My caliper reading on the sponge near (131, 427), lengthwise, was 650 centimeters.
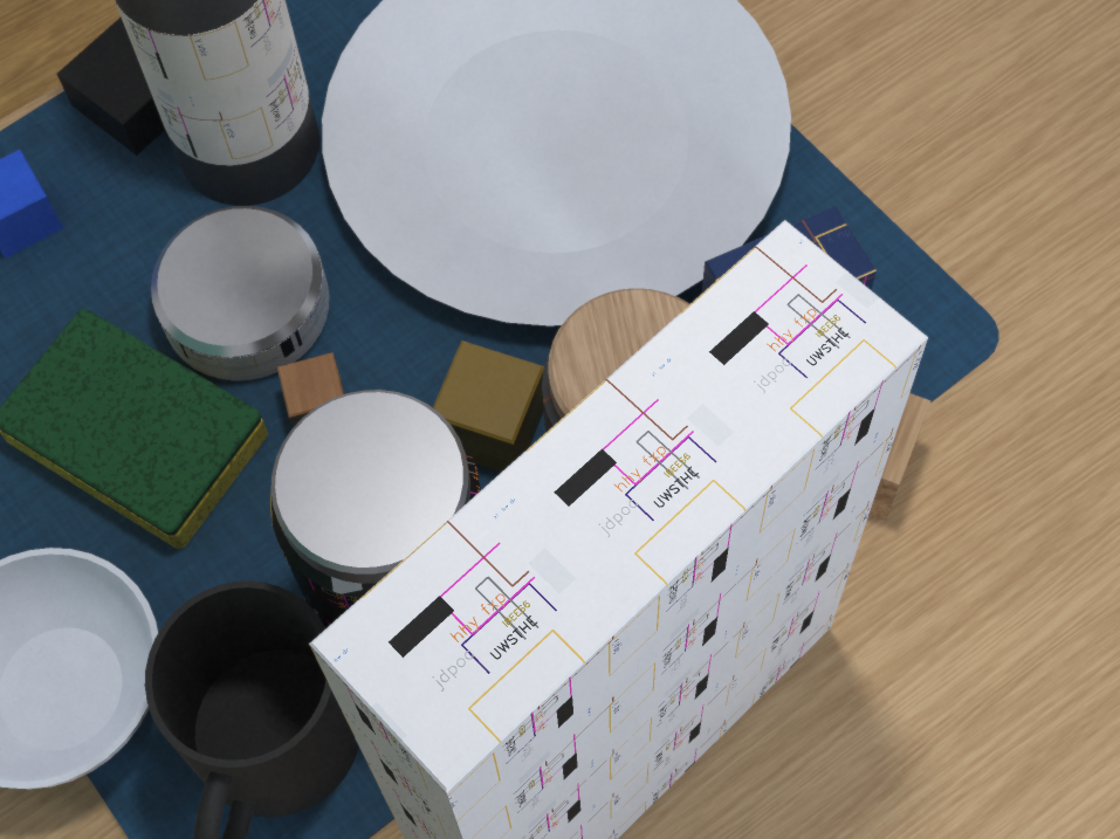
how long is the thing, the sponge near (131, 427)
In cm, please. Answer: That 650 centimeters doesn't fit this picture. I'd estimate 11.5 centimeters.
